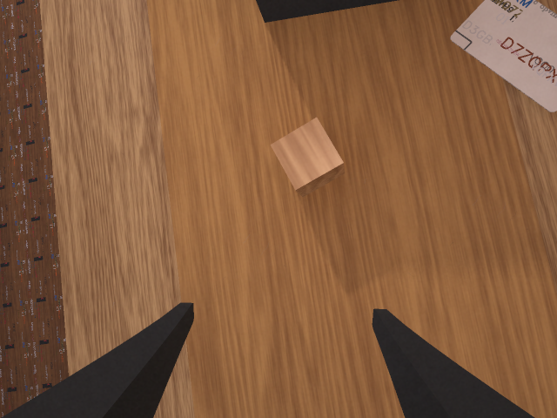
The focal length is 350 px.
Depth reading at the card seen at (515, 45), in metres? 0.241 meters.
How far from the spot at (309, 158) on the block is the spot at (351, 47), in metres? 0.102 meters.
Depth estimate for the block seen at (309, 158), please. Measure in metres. 0.227 meters.
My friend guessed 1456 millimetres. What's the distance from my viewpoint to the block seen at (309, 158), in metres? 0.227 meters.
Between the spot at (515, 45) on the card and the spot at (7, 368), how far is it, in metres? 1.77 meters.
